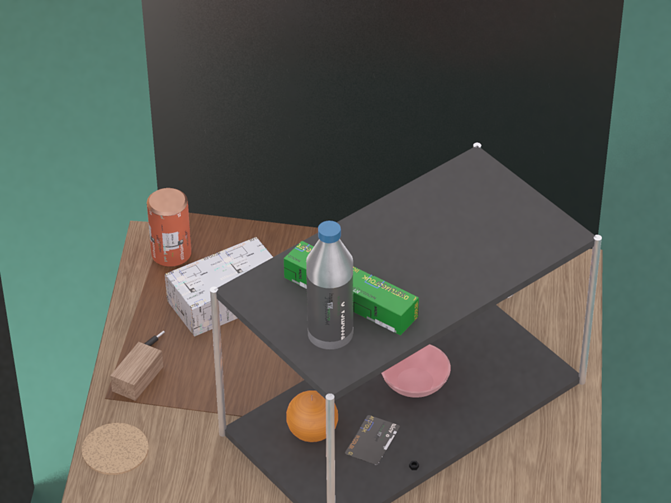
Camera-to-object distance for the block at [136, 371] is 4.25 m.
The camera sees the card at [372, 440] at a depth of 4.15 m.
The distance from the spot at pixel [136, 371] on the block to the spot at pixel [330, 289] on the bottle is 0.7 m.
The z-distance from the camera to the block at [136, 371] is 4.25 m.
